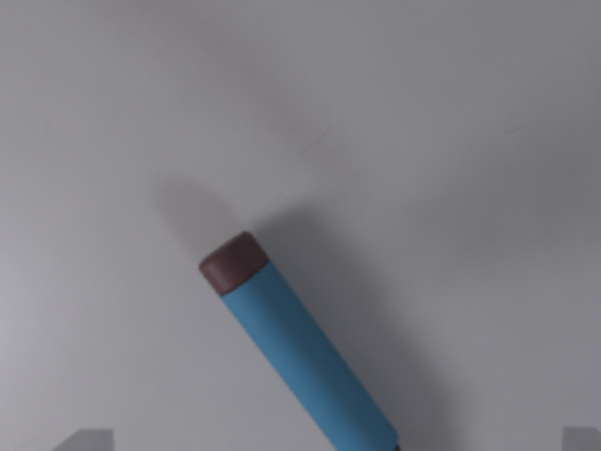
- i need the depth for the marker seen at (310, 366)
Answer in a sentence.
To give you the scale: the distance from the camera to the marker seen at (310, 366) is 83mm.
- The distance between the lens and the marker seen at (310, 366) is 83mm.
